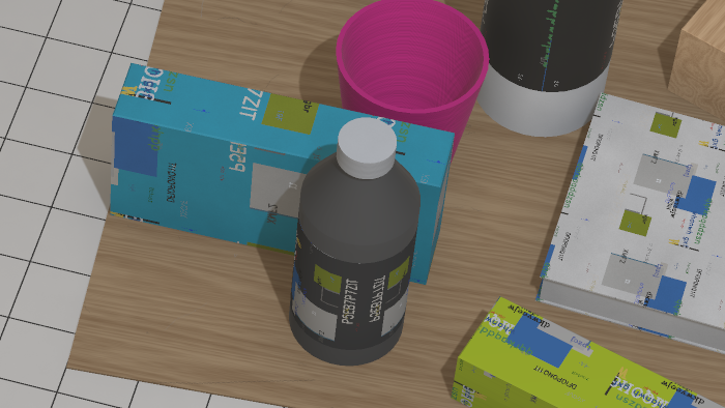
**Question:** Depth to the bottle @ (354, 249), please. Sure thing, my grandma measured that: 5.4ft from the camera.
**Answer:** According to the information above, 5.4ft.

